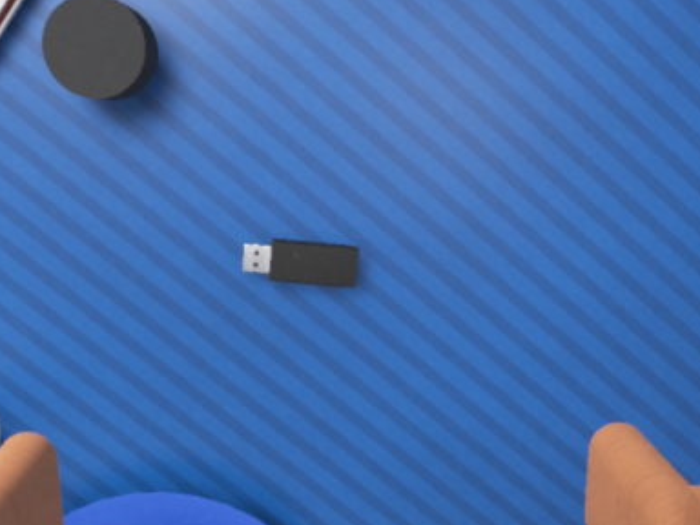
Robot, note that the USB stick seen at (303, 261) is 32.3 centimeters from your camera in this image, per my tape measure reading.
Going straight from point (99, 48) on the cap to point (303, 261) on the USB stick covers 11.9 centimeters.
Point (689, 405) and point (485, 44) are 19.1 centimeters apart.
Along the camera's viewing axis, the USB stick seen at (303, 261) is 32.3 centimeters out.
